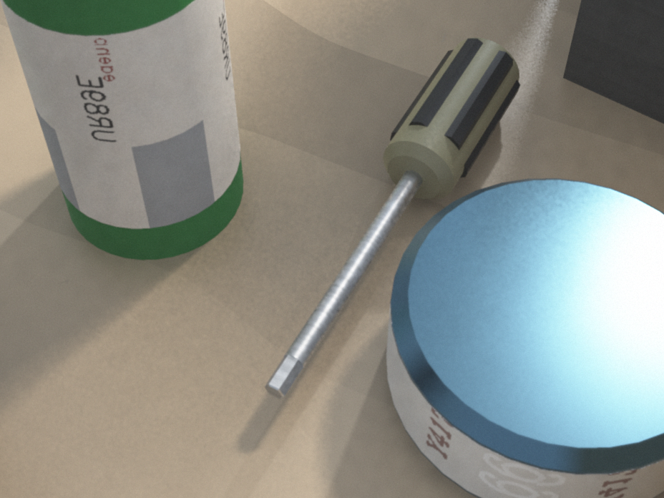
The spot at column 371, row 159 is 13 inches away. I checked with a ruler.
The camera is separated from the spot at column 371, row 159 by 13 inches.
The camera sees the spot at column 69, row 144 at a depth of 10.8 inches.
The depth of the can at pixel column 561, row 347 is 9.8 inches.
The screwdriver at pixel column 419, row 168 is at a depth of 12 inches.
